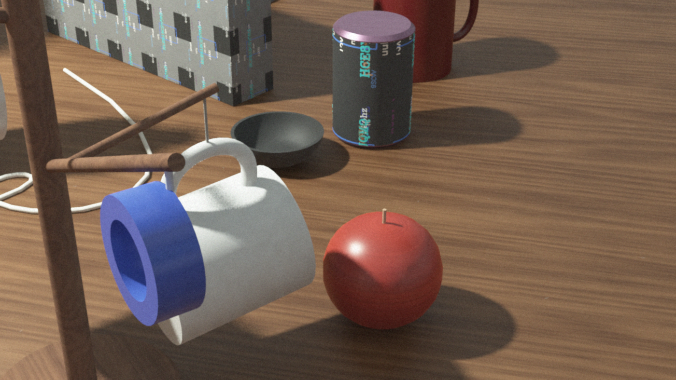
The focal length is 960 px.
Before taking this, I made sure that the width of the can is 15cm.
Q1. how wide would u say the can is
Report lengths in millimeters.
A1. 150 millimeters

